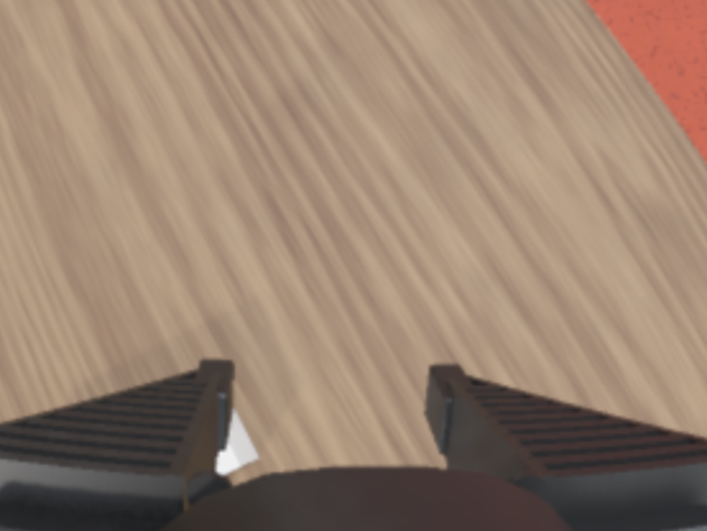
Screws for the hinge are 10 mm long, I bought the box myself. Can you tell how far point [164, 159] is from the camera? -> 303 mm
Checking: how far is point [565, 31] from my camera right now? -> 302 mm
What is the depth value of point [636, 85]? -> 296 mm
